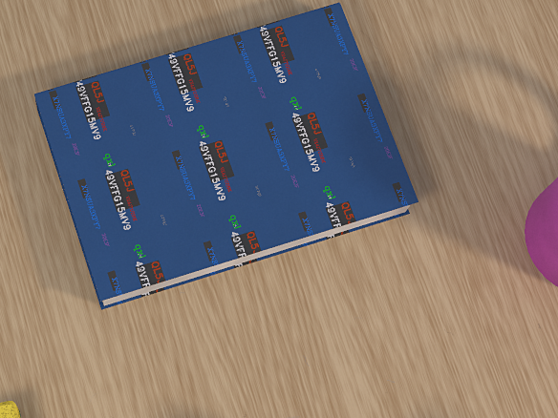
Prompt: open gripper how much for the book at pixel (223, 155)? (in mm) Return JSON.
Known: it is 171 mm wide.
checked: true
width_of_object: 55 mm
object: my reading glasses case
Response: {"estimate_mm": 171}

